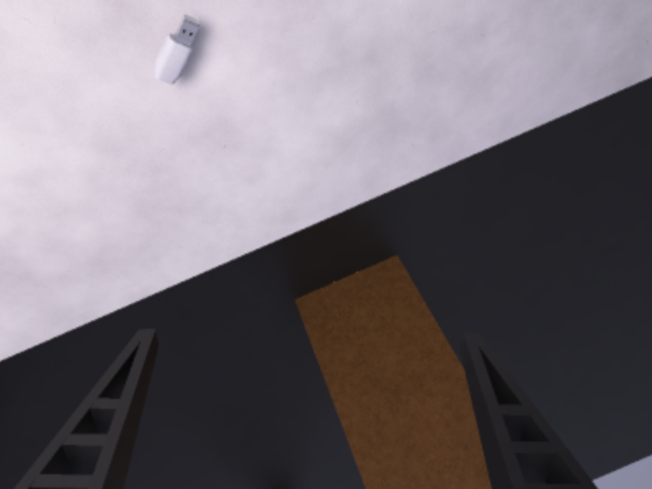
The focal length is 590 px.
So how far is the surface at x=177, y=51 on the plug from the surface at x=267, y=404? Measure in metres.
2.12

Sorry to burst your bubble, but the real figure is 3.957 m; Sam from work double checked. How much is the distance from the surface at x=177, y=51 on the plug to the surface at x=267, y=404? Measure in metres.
3.957

